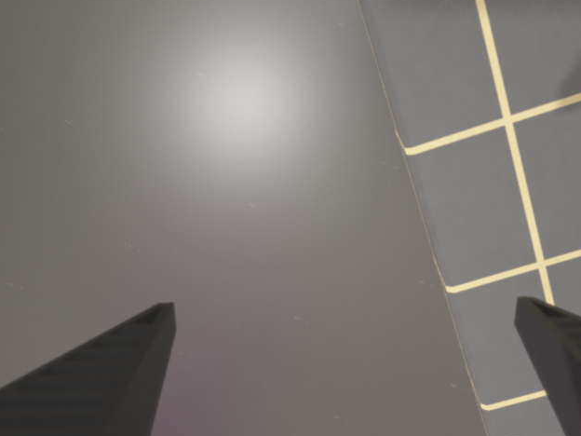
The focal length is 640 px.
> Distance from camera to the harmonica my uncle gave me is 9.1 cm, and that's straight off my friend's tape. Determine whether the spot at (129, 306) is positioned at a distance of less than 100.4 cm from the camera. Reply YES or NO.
NO
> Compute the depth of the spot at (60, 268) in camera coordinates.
roughly 121.1 cm
